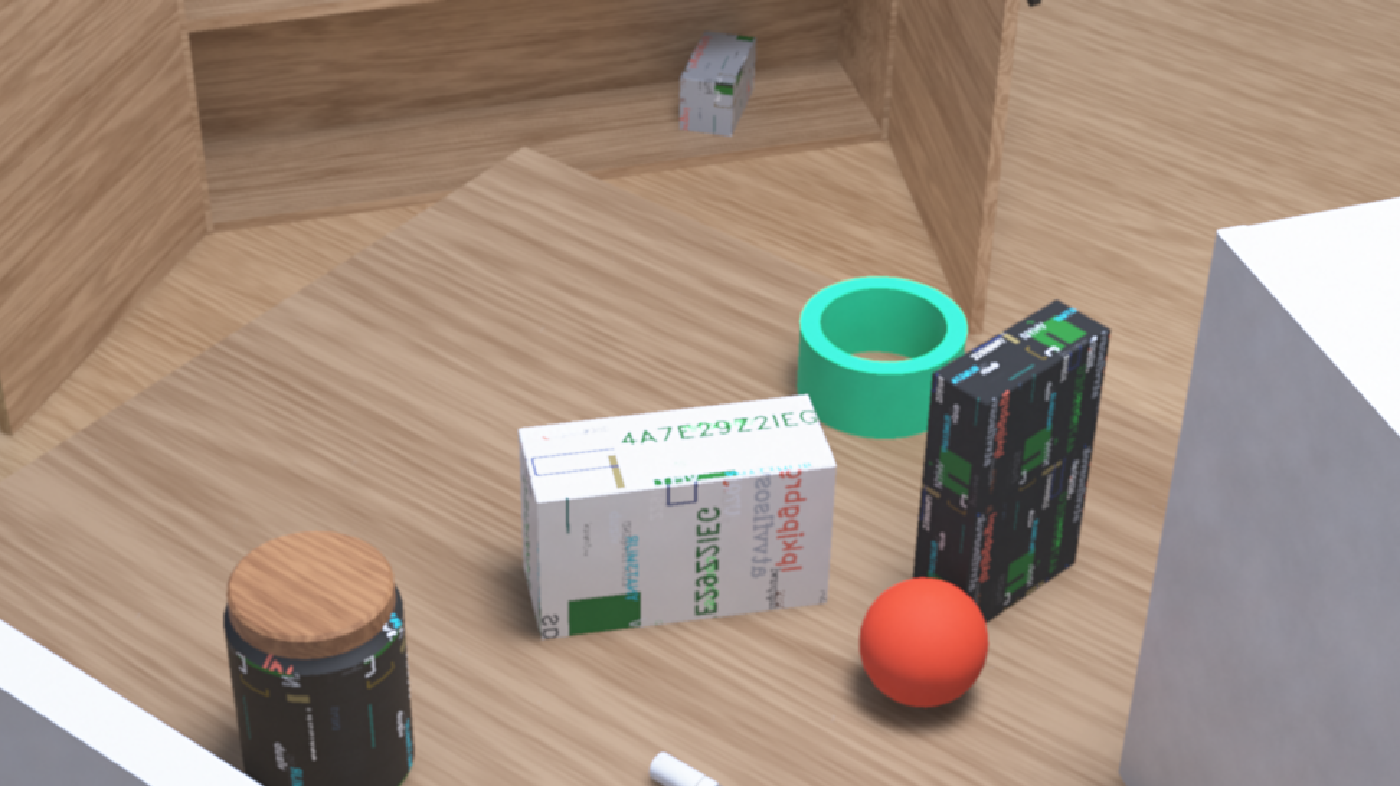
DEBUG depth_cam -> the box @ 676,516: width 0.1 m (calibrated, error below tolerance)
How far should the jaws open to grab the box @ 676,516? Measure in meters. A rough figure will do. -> It's 0.1 m.
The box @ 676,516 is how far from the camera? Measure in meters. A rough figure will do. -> That's 1.2 m.
